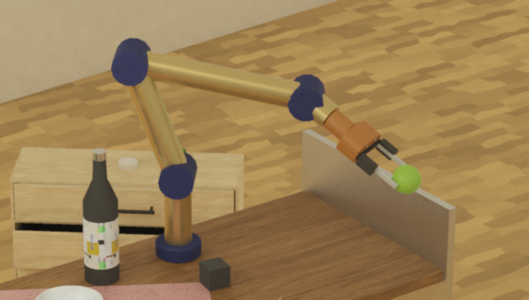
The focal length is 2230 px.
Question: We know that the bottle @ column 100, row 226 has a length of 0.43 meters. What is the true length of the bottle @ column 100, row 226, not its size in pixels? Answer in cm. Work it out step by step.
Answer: Actual size = 43.0 cm (your figure)
There's nothing to calculate: the length is 43.0 cm.
